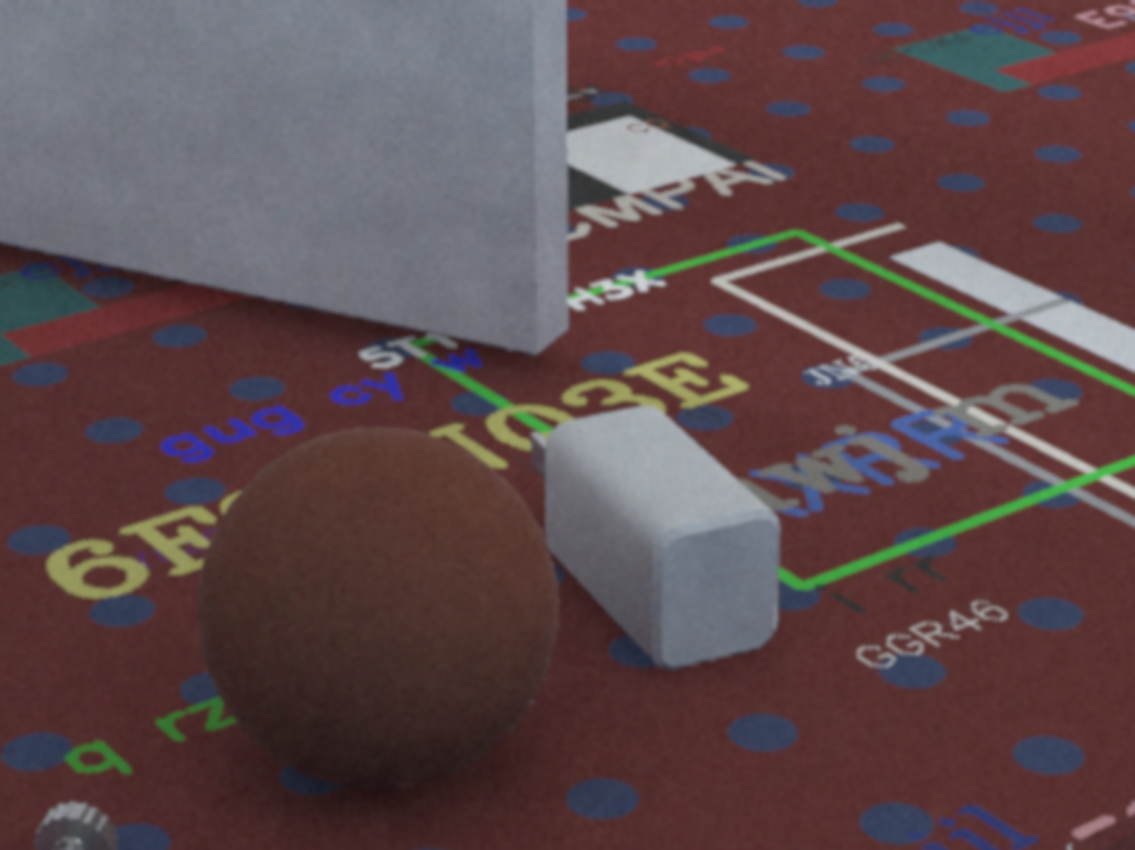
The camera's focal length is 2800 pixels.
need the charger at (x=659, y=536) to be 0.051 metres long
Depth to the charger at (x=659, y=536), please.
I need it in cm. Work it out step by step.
True span: about 5.4 cm
Opposite edges: (562, 425), (765, 643)
Span in the image = sqrt((765 - 562)^2 + (643 - 425)^2) = 298 px
Distance from the camera = focal length * true span / span in the image = 2800 * 5.4 / 298 = 50.7 cm
